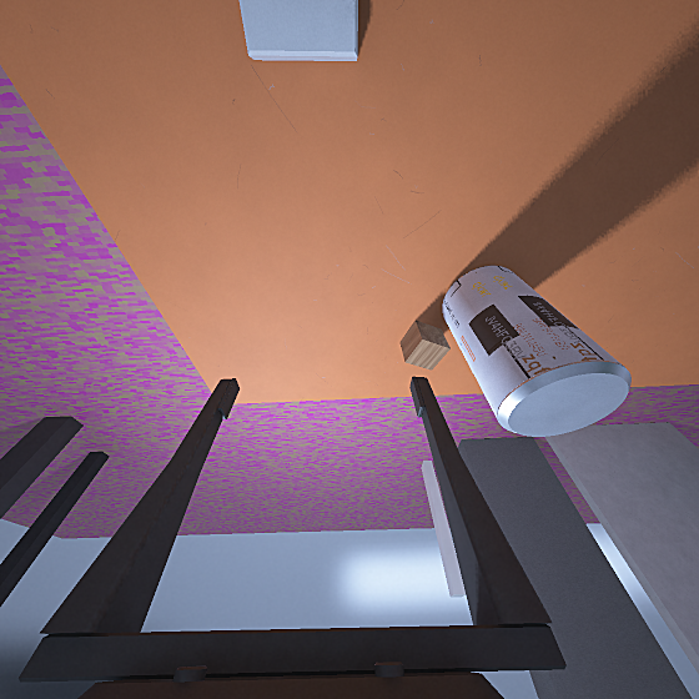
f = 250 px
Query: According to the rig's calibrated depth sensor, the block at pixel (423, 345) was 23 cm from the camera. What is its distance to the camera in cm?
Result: The depth is 23 cm.
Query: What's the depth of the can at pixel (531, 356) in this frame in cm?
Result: That's 14 cm.
